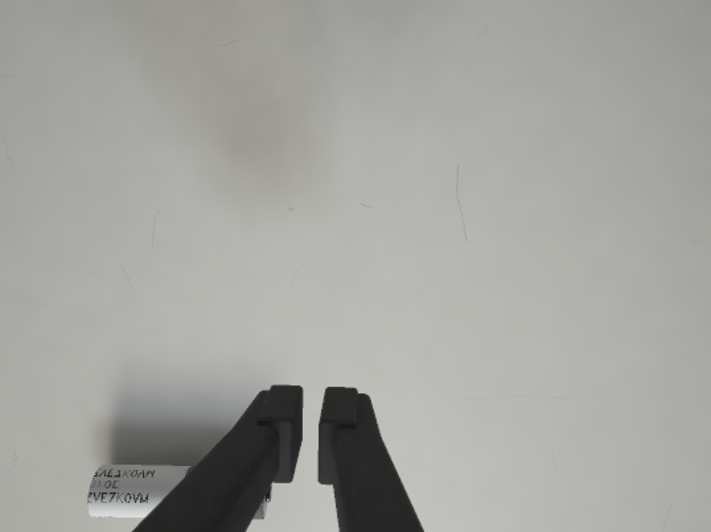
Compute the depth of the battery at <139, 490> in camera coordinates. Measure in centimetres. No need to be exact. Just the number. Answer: 14
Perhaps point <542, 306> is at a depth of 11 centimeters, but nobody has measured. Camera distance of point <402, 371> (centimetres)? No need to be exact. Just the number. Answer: 16
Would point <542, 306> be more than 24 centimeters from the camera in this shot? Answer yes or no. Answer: no
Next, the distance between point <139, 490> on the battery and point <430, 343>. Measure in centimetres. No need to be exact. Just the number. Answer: 10
